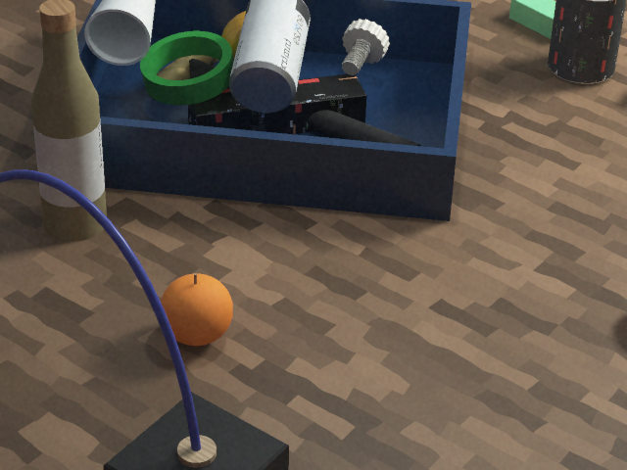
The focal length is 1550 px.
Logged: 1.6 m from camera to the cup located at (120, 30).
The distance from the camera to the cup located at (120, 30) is 1.6 m.
